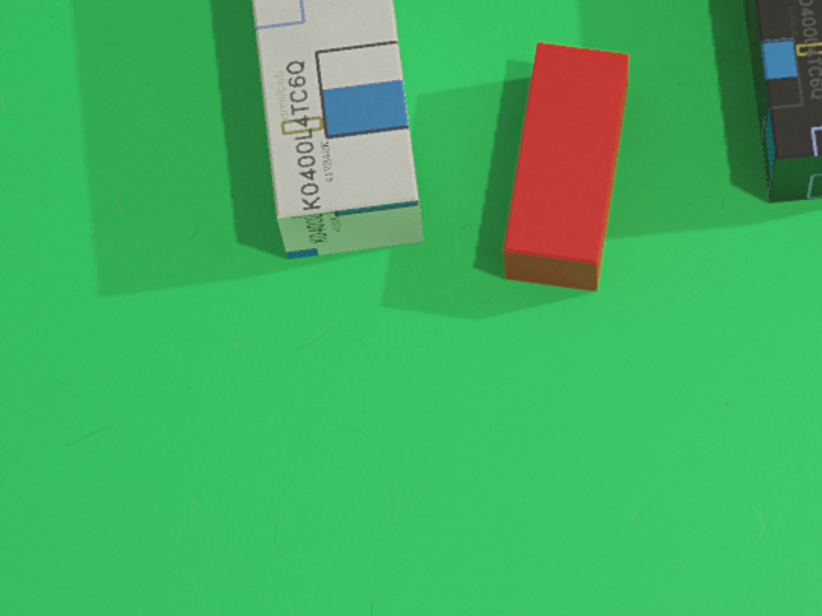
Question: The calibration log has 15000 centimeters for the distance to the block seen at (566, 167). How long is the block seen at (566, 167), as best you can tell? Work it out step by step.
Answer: 15000 centimeters can't be right, so I'll go by the picture.
Depth ≈ 98.2 cm
Opposite edges: (548, 283), (583, 49)
Span in pixels = √((583 - 548)² + (283 - 49)²) = 237 px
Focal length ≈ 3360 px
Real span = depth · span in pixels / focal length = 98.2 · 237 / 3360 = 6.9 cm
